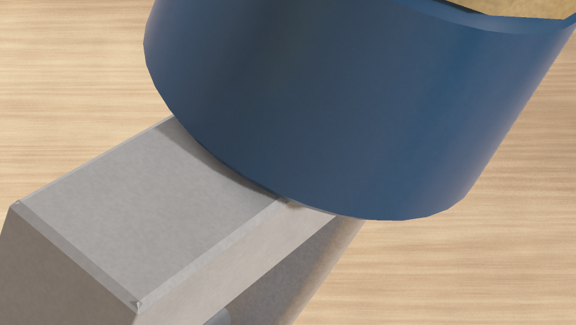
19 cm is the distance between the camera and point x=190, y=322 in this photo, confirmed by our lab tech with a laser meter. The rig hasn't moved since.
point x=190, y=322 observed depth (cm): 19
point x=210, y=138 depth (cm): 18.8
